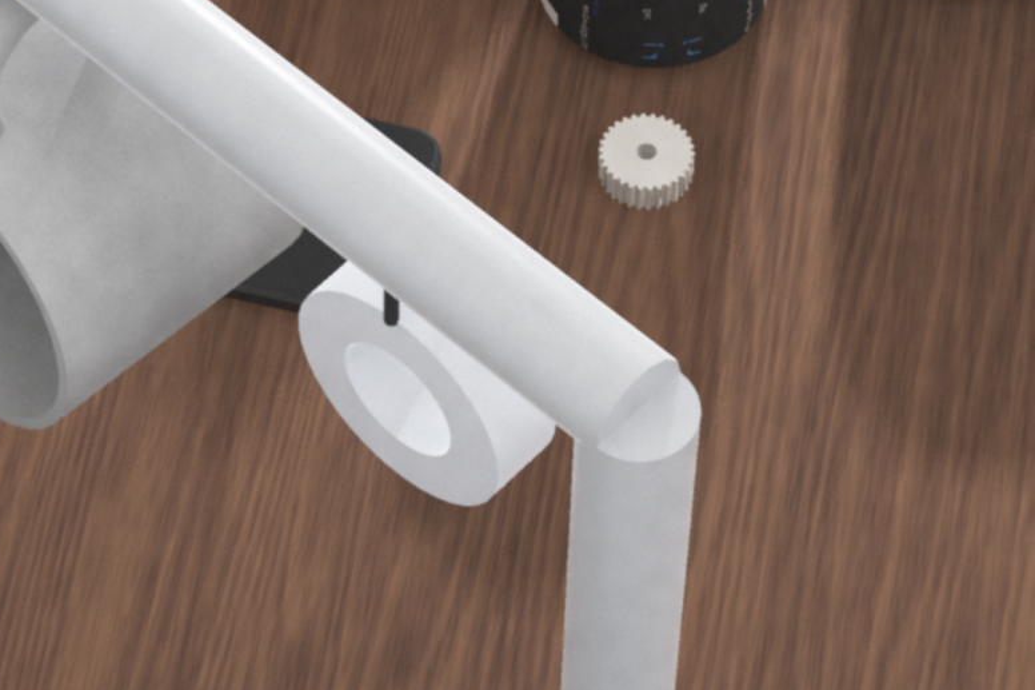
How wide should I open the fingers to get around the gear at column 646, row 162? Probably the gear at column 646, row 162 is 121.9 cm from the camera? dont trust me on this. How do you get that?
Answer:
Distance ≈ 143.5 cm
Endpoints: (598, 161), (692, 161)
Size in pixels = 692 - 598 = 94 px
Focal length ≈ 4420 px
Physical size = distance · size in pixels / focal length = 143.5 · 94 / 4420 = 3.1 cm
